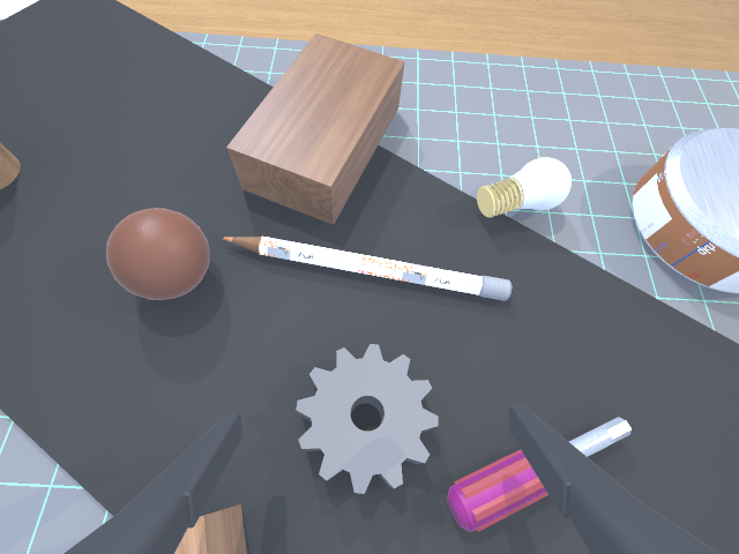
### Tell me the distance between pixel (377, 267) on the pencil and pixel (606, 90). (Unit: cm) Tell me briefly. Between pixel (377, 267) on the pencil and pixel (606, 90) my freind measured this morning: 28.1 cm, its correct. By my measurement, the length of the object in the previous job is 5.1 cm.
According to the information above, 28.1 cm.

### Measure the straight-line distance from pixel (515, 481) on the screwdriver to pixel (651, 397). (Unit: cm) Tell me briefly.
10.9 cm

